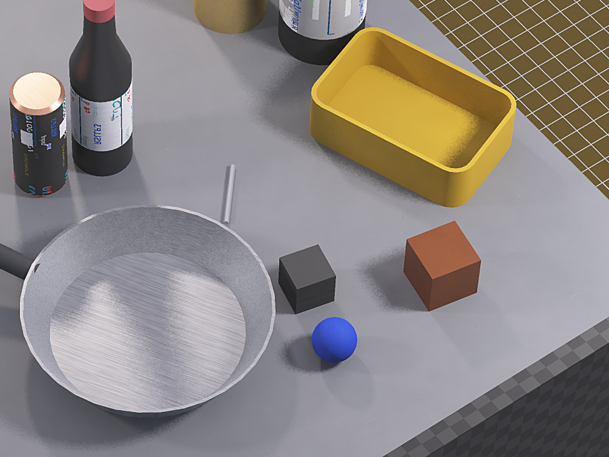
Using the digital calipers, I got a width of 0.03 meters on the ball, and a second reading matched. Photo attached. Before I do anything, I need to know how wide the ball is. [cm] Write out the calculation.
True size ≈ 3.0 cm (your figure)
So the width is 3.0 cm.
